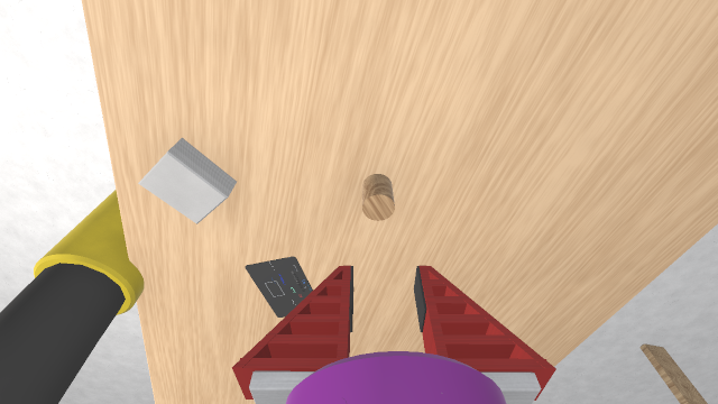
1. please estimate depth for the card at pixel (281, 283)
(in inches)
13.7 inches
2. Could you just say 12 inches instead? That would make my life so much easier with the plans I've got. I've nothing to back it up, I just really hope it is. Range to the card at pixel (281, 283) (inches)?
13.7 inches
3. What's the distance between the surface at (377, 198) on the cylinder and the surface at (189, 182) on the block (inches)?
5.5 inches
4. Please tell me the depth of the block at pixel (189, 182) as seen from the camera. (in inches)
9.8 inches
